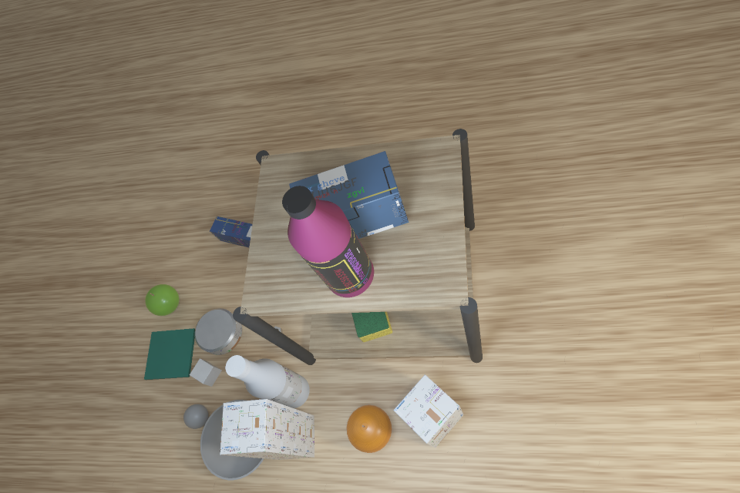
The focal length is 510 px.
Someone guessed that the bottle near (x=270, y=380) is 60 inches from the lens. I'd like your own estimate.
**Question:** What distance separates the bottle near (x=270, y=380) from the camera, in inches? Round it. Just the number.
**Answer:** 30

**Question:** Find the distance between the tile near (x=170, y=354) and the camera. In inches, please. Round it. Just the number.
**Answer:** 39

